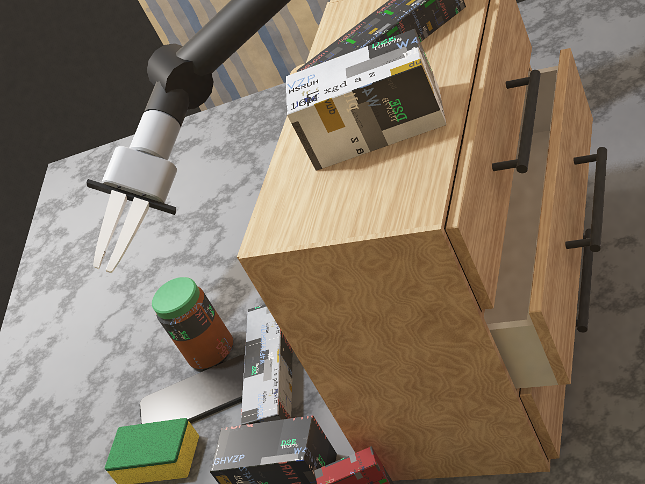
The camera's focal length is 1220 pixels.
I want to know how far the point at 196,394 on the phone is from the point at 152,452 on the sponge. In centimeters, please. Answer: About 11.4 cm apart.
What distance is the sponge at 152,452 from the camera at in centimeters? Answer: Somewhere near 147 cm.
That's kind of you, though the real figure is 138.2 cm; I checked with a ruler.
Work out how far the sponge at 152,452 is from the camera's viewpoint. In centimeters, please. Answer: The camera is 138.2 cm from the sponge at 152,452.
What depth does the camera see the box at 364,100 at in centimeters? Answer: 107.2 cm.
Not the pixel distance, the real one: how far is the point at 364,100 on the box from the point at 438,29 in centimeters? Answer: Straight line: 18.4 cm.
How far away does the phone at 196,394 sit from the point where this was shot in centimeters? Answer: The depth is 146.4 cm.
